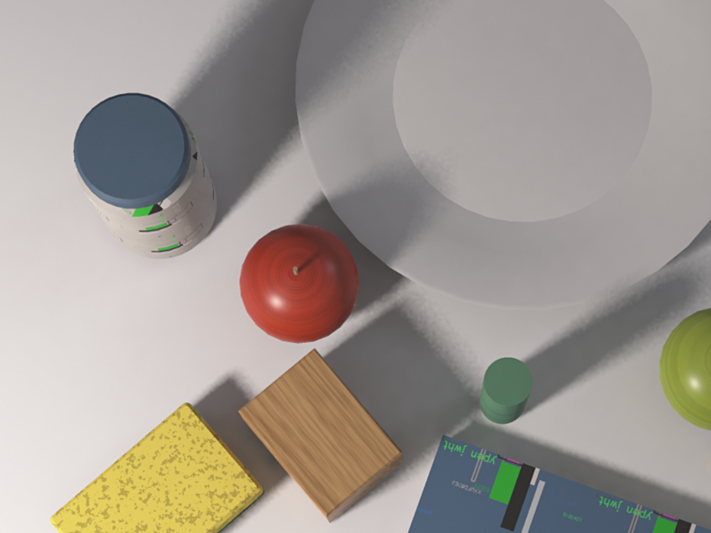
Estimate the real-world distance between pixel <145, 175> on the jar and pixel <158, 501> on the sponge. Straight line: 18.7 cm.
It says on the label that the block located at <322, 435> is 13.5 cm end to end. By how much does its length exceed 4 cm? It works out to 9.5 cm.
